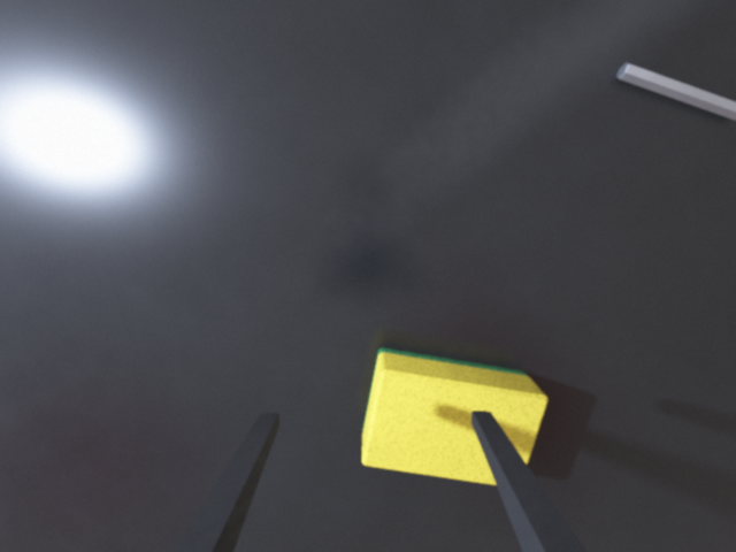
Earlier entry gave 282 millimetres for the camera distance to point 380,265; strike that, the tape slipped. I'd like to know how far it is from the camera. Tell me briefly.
Estimated at 221 millimetres.
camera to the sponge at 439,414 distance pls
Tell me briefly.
Estimated at 208 millimetres.
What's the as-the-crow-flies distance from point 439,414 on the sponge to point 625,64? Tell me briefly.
Roughly 217 millimetres in a straight line.
